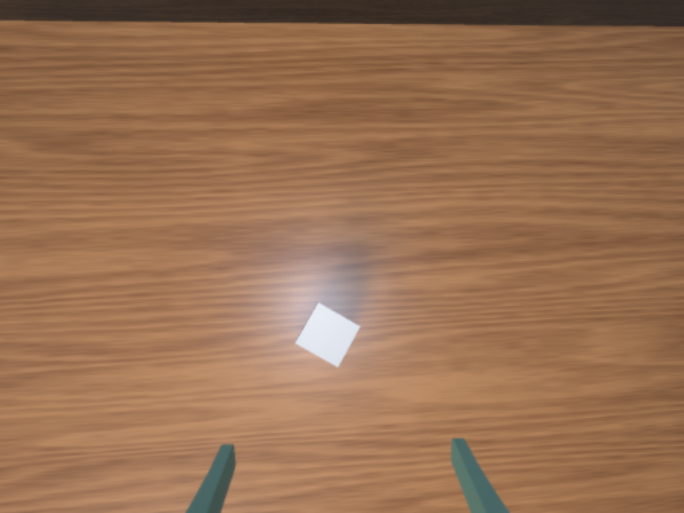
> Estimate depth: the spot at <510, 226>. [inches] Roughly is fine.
Its depth is about 13 inches.
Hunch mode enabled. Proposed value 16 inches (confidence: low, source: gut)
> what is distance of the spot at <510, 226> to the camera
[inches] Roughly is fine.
The spot at <510, 226> sits about 13 inches away.
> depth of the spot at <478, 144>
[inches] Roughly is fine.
13 inches.
